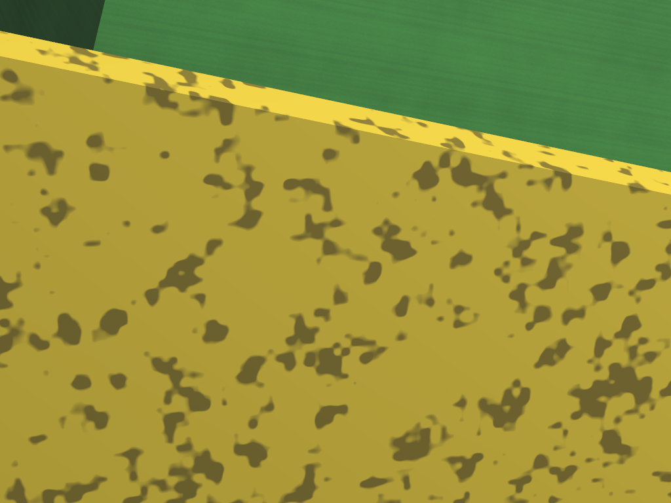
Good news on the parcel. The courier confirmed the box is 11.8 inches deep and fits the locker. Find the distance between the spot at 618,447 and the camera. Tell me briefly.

Depth: 20.7 inches.

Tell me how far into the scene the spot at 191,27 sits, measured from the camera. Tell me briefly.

It's roughly 30.3 inches from the lens.

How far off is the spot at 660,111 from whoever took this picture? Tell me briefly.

34.6 inches, roughly.

